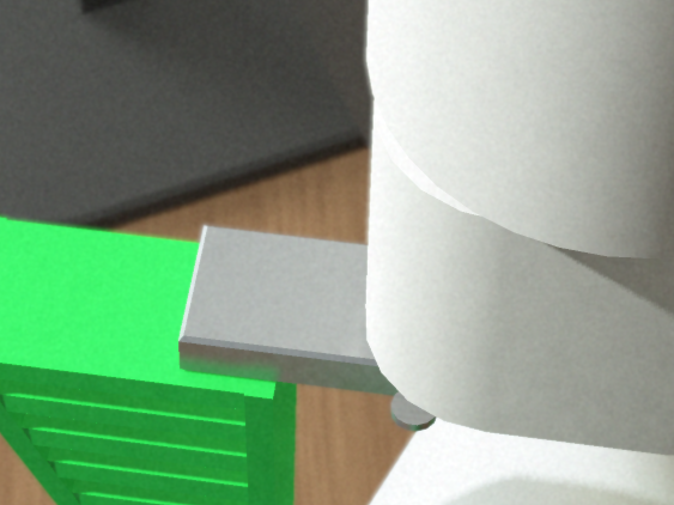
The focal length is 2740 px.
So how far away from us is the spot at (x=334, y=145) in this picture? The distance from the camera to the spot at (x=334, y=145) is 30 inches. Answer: 30 inches
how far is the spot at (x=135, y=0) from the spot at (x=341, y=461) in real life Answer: 6.5 inches
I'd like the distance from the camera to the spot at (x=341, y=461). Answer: 27.8 inches
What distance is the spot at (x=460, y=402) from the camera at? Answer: 9.6 inches
